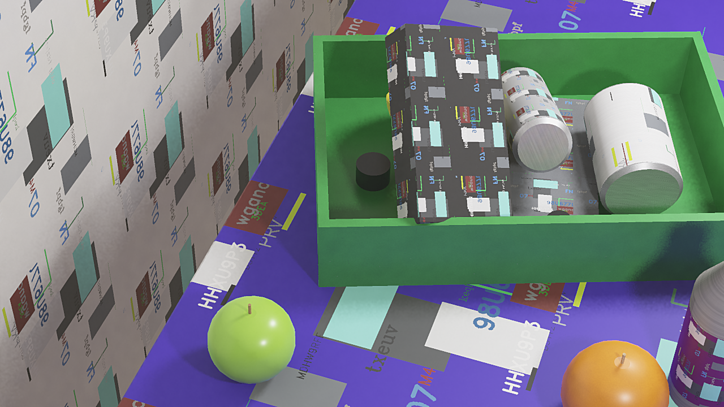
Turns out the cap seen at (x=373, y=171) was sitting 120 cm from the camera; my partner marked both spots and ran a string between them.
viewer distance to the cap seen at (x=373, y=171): 120 cm.
